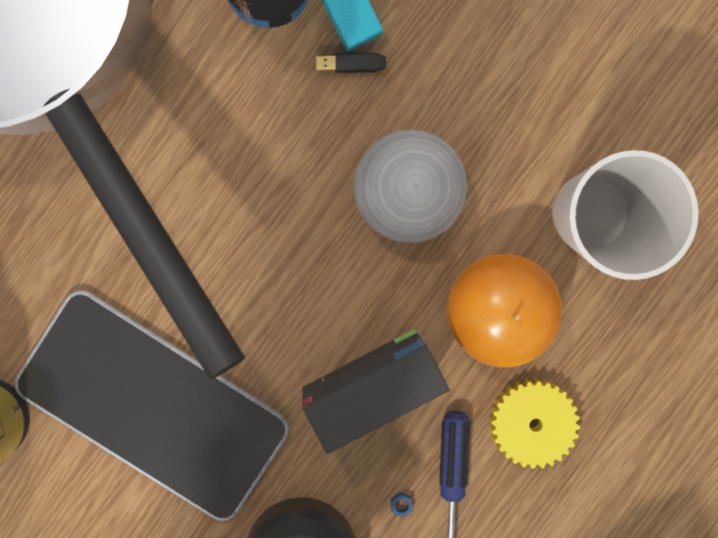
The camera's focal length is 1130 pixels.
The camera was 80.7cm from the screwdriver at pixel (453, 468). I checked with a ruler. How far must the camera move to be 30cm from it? It works out to 50.7cm.
